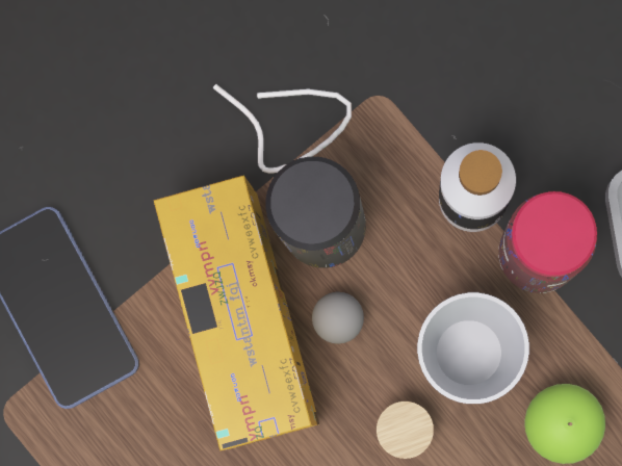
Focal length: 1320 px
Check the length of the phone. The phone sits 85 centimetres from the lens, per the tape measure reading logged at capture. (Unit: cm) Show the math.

Depth ≈ 85.0 cm (as stated)
Edges: (13, 224), (103, 390)
Span in pixels = √((103 - 13)² + (390 - 224)²) = 189 px
Physical span = depth × span in pixels / focal length = 85.0 × 189 / 1320 = 12.2 cm
